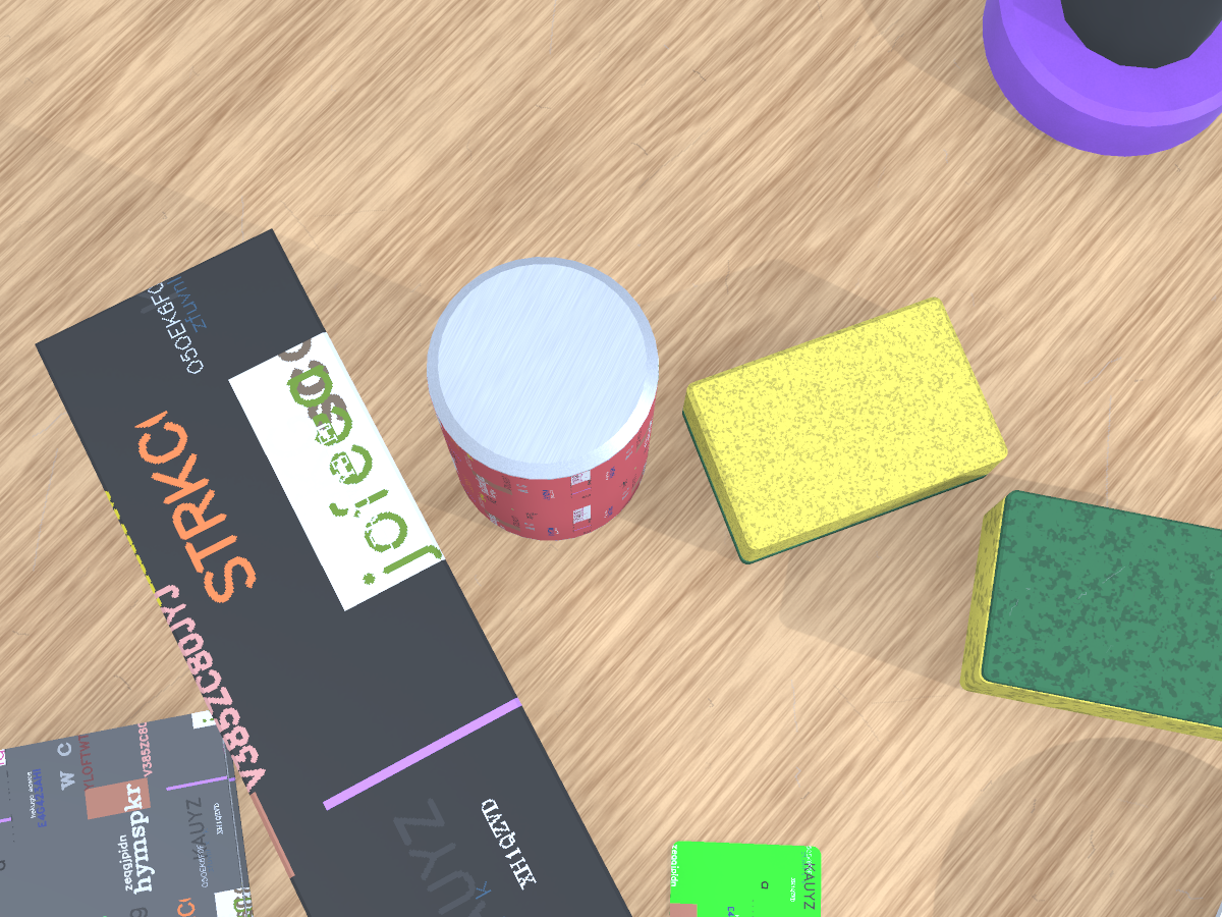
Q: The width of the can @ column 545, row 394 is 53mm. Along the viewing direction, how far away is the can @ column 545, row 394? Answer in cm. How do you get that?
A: Real span = 5.3 cm (given)
Opposite edges: (443, 432), (658, 361)
Span in pixels = sqrt((658 - 443)^2 + (432 - 361)^2) = 226 px
Focal length ≈ 1580 px
Distance from the camera = focal length * real span / span in pixels = 1580 * 5.3 / 226 = 37.1 cm
